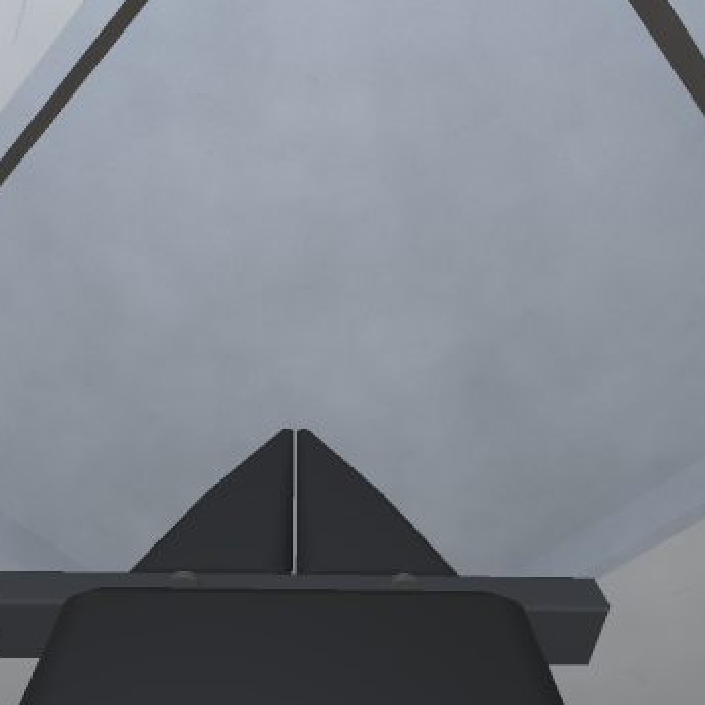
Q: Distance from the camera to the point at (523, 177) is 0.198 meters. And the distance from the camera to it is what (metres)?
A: 0.198 m
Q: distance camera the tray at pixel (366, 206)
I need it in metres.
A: ~0.197 m
